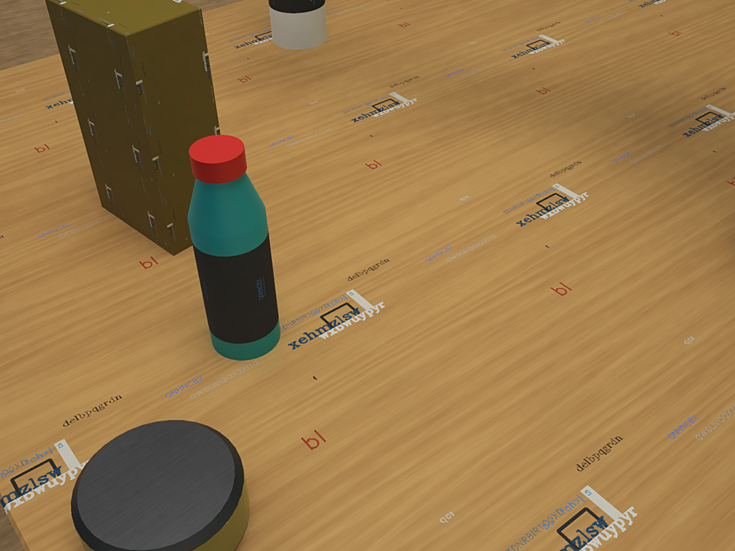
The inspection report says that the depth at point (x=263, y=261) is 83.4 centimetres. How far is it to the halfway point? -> 41.7 centimetres
